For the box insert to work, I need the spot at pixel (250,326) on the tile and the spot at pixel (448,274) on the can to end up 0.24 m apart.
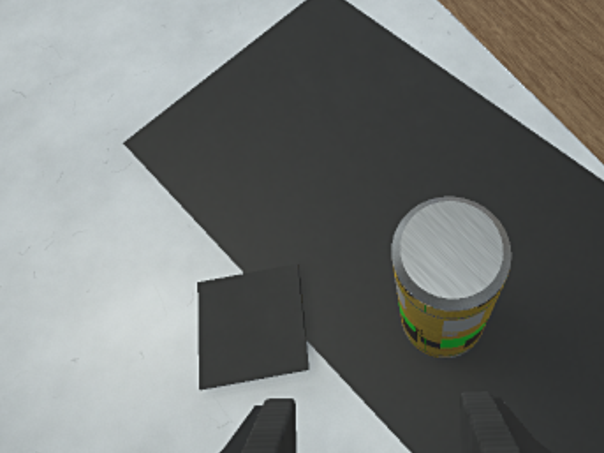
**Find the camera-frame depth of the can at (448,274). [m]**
0.239 m

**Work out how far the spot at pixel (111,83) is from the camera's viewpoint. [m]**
0.494 m

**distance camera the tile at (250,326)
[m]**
0.385 m

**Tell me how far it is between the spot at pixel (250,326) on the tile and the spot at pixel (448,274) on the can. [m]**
0.18 m

